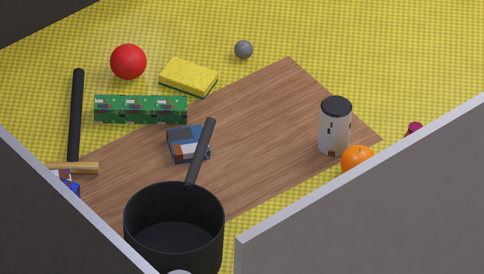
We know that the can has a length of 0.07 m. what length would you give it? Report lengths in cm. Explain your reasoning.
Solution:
True span: about 7.0 cm (given)
There's nothing to calculate: the length is 7.0 cm.
